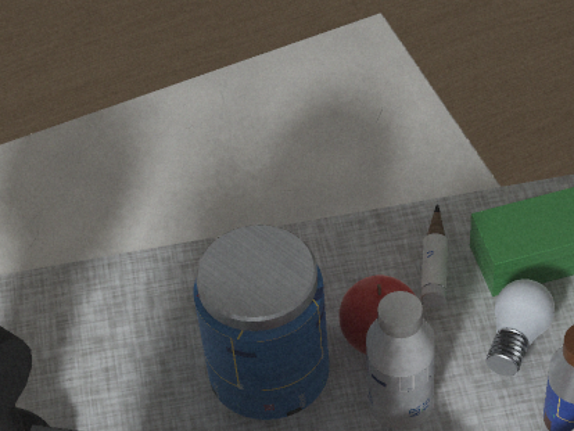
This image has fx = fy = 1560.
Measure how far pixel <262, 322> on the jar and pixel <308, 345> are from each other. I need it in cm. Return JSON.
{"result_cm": 5.4}
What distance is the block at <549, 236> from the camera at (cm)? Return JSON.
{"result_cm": 117.1}
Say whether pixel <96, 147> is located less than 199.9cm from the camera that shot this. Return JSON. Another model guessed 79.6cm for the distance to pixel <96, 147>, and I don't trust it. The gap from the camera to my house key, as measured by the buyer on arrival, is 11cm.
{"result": true}
